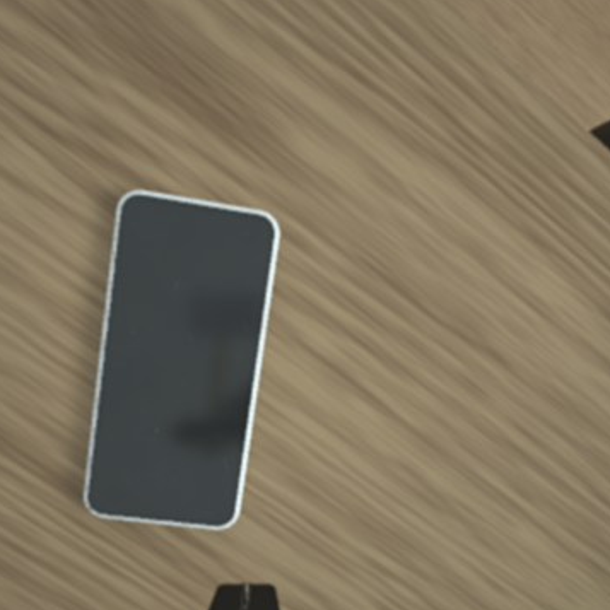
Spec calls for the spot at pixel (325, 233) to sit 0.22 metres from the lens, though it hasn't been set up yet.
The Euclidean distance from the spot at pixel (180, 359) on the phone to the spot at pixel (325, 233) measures 0.092 metres.
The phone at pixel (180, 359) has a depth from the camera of 0.239 metres.
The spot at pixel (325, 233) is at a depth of 0.259 metres.
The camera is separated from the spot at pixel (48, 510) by 0.235 metres.
